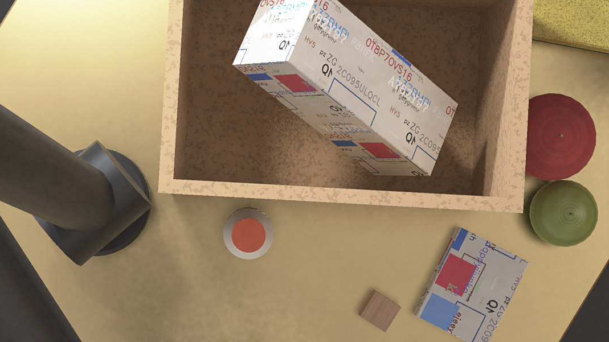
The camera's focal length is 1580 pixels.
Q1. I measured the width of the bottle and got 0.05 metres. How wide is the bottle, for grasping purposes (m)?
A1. 0.05 metres

